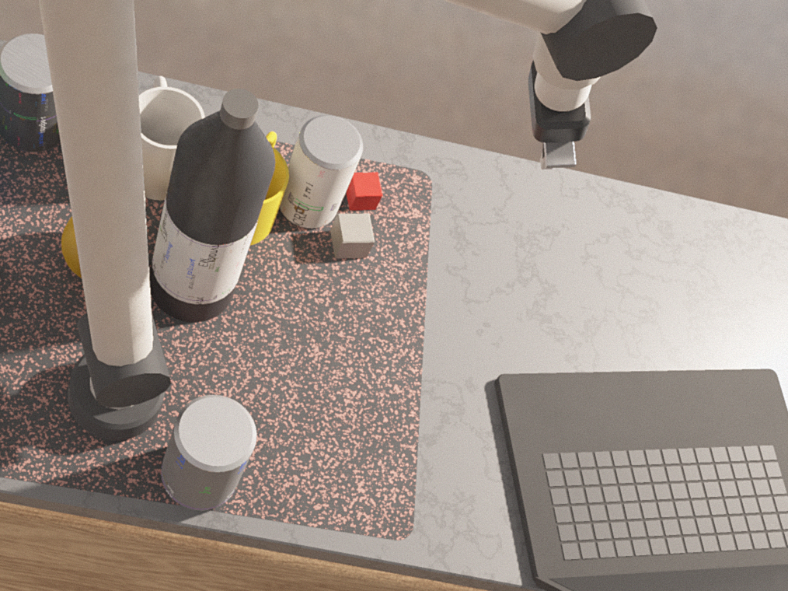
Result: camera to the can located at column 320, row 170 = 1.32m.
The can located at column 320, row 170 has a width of 0.06m.
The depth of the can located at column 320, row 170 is 1.32m.
